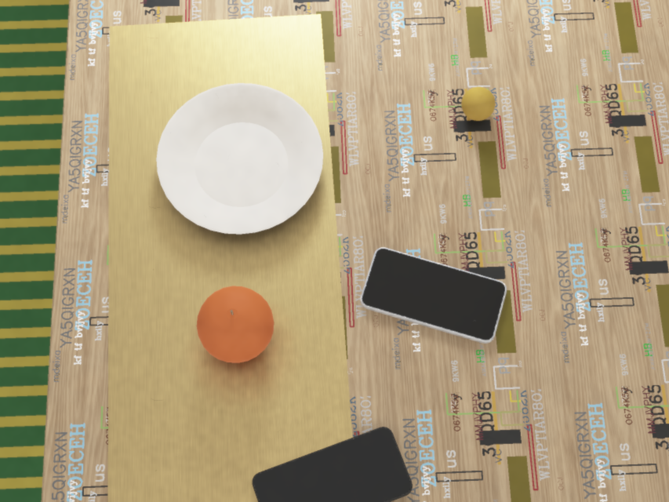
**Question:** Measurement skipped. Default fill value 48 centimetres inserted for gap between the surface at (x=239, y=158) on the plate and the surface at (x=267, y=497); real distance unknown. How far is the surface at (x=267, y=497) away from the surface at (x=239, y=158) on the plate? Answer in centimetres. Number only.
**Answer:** 39.2

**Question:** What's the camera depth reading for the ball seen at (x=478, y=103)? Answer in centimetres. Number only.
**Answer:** 126

